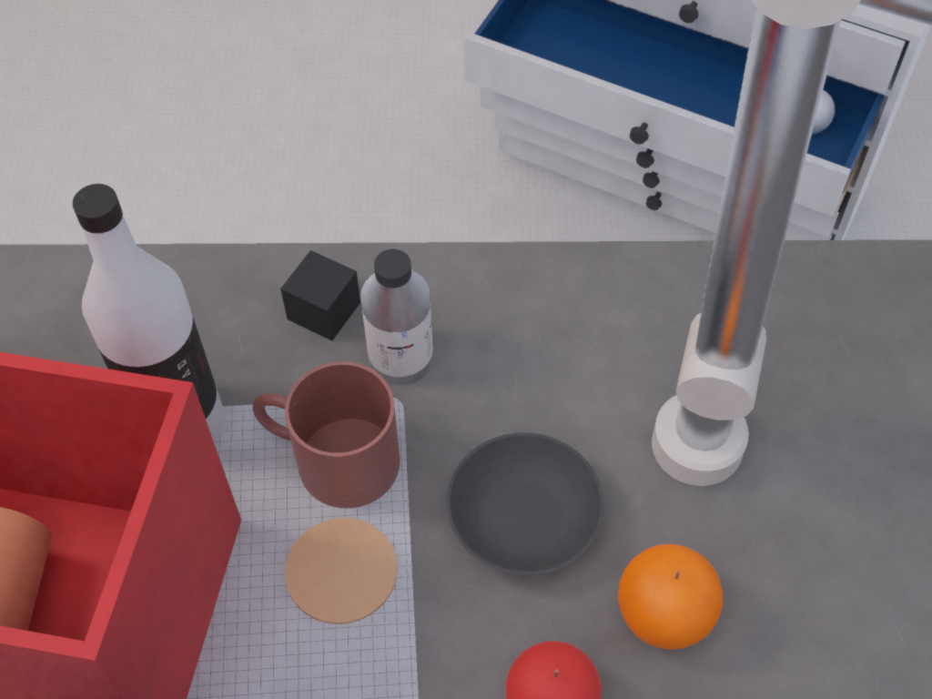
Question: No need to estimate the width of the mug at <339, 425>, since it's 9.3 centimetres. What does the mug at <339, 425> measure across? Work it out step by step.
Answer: Actual size ≈ 9.3 cm (your figure)
No estimate is needed, so the answer is 9.3 cm.
